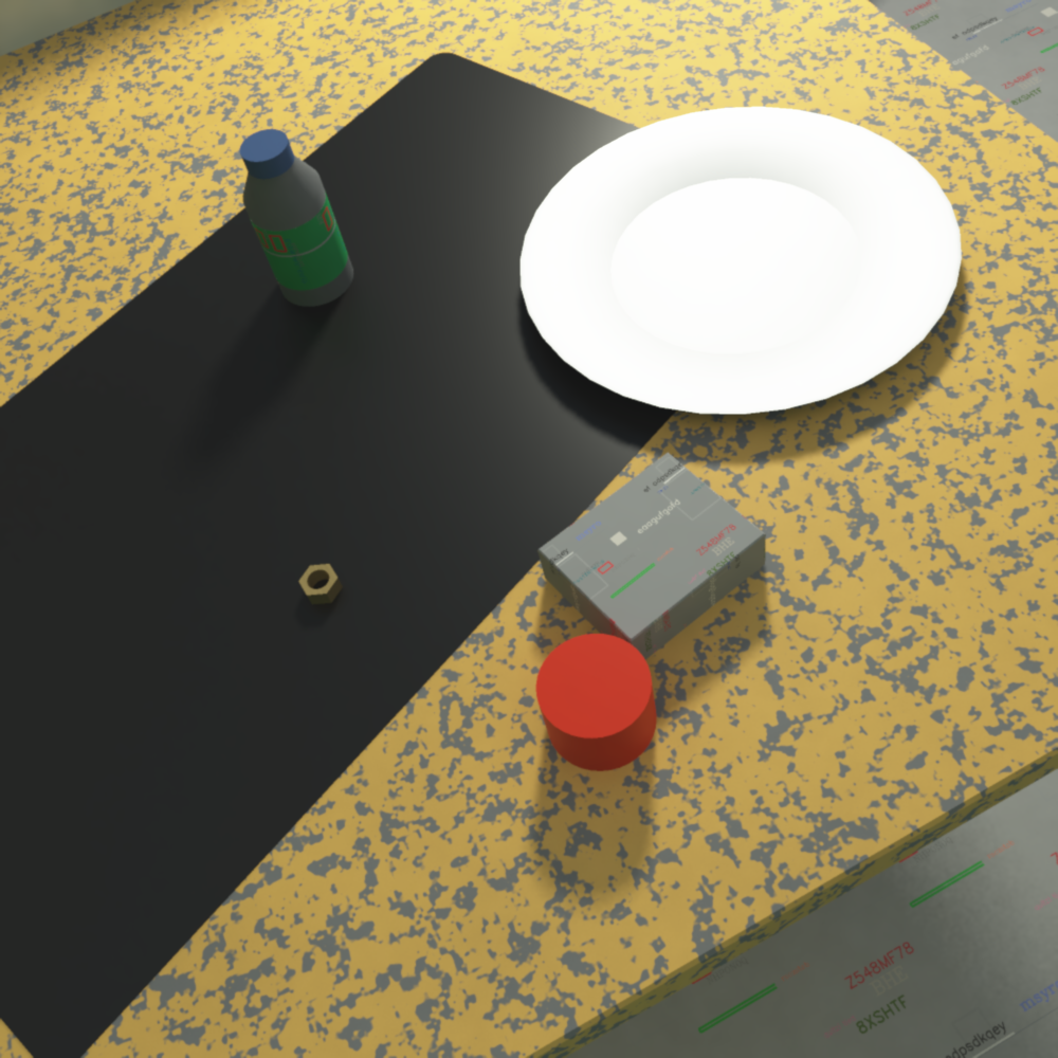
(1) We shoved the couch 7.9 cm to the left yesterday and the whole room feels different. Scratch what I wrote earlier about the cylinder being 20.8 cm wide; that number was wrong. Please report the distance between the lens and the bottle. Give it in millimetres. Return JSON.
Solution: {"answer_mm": 746}
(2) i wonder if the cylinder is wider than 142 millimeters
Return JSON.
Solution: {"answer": false}
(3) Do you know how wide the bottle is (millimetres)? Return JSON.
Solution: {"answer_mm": 49}
